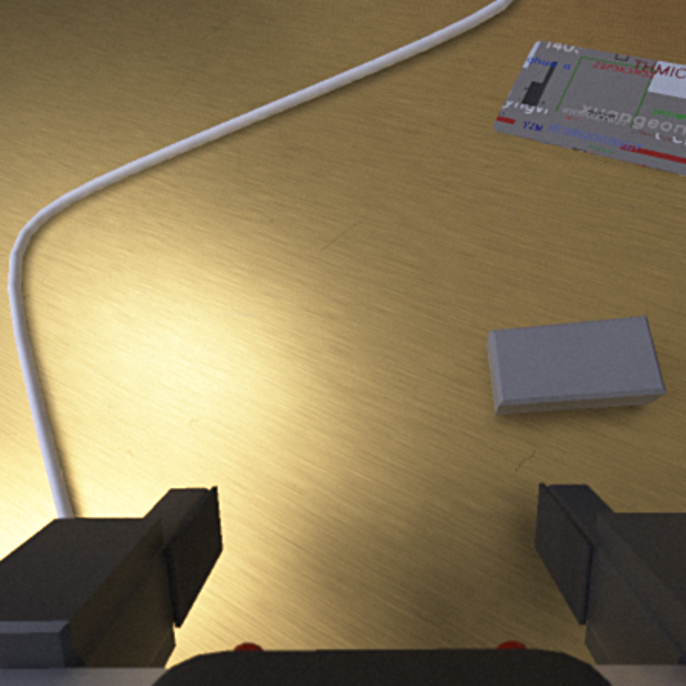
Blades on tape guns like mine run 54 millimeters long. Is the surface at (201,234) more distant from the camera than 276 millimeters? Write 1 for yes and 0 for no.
0

